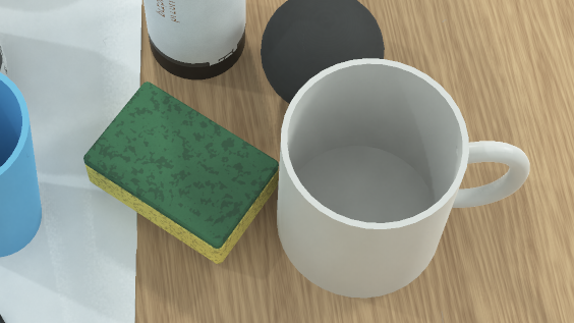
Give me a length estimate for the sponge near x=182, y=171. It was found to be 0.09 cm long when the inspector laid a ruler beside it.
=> About 0.09 meters, going by the photo. Is 0.09 cm a typo?
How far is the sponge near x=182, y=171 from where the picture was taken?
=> Close to 0.651 meters.
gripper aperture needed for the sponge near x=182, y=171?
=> Close to 0.061 meters.
